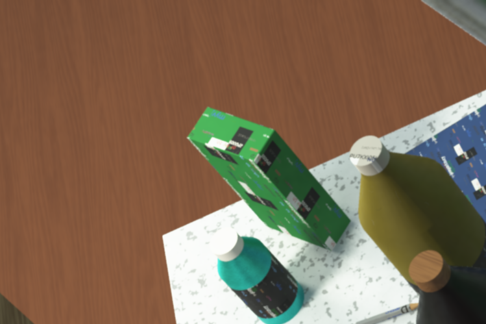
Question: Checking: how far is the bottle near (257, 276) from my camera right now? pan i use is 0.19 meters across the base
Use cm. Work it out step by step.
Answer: Physical size ≈ 5.1 cm
Endpoints: (235, 293), (274, 256)
Size in the image = √((274 − 235)² + (293 − 256)²) = 54 px
Focal length ≈ 2440 px
Distance = focal length × physical size / size in the image = 2440 × 5.1 / 54 = 230.4 cm
